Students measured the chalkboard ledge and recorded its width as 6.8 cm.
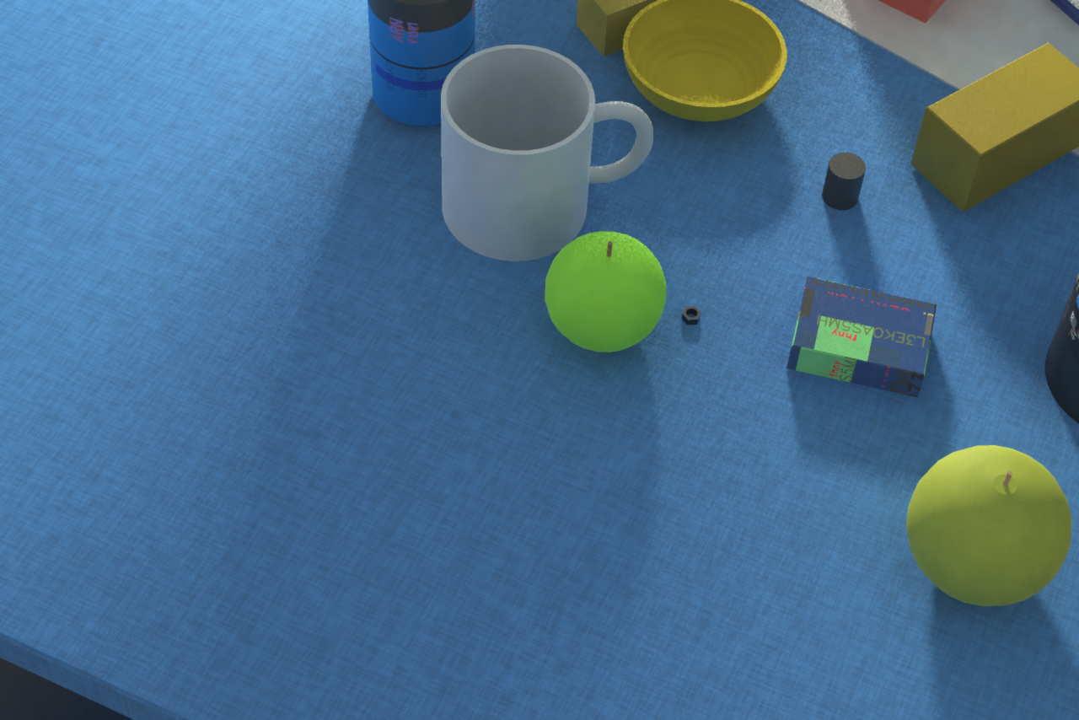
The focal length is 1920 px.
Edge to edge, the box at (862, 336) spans 7.3 cm.
